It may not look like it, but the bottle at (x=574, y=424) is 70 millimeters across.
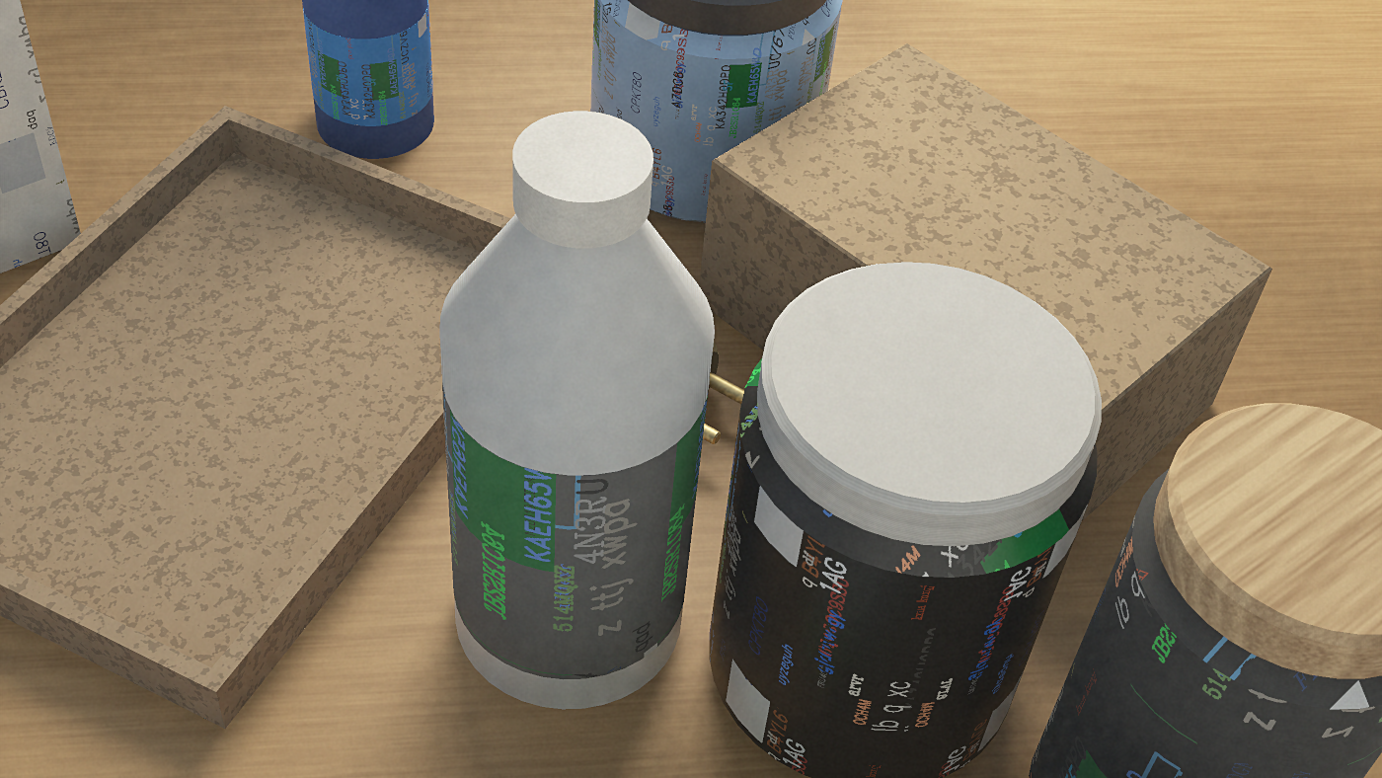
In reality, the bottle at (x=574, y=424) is 70 millimeters wide.
